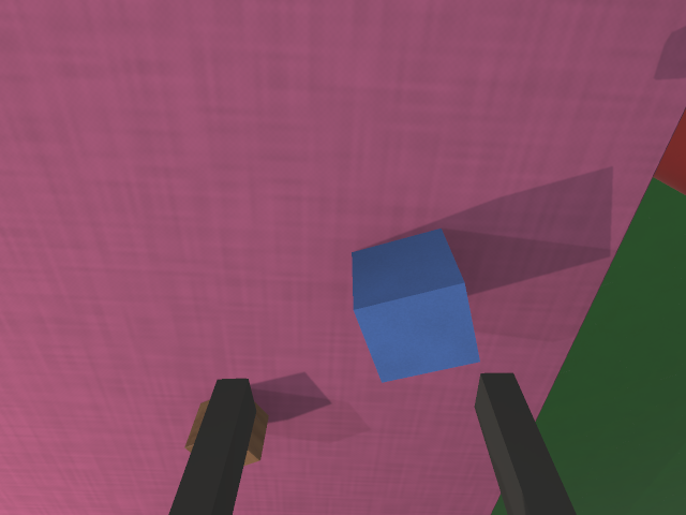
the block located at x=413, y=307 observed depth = 14 cm
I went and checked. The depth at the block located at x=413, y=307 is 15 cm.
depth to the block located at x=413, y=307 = 15 cm
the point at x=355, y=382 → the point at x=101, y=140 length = 17 cm
